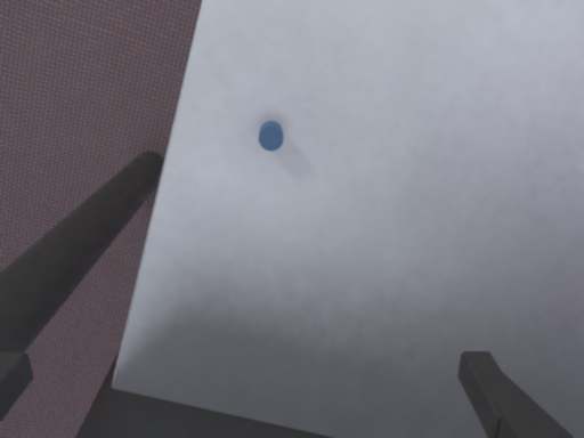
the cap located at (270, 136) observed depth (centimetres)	37.8
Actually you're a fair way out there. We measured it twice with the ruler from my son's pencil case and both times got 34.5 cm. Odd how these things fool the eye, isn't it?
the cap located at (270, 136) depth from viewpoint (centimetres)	34.5
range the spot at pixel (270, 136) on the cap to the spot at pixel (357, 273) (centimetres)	15.1
